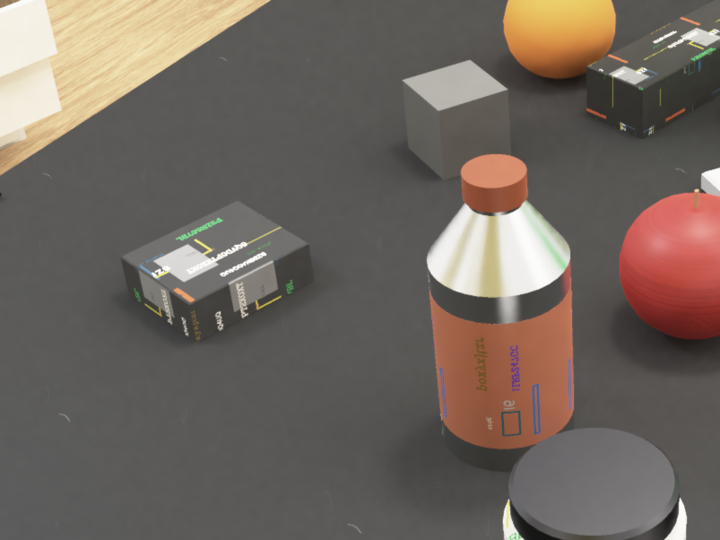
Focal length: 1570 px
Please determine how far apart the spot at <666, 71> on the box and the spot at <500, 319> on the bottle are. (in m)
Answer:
0.368
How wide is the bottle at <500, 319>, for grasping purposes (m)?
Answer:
0.066
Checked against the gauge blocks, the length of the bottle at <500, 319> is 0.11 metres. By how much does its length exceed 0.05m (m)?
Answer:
0.06
